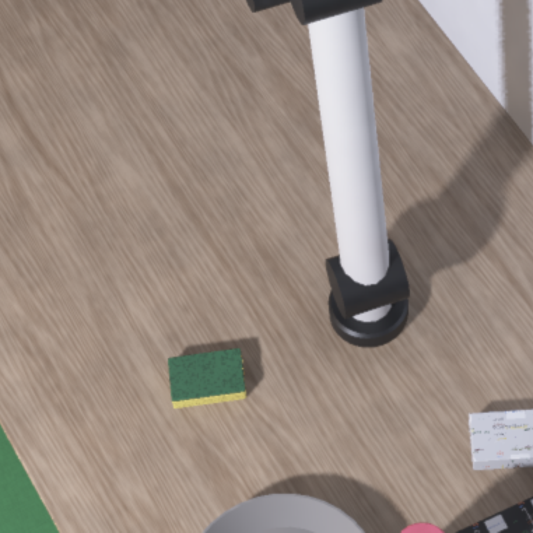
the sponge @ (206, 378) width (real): 0.09 meters.
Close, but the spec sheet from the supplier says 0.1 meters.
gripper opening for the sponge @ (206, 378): 0.1 meters.
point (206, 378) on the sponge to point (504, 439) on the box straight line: 0.41 meters.
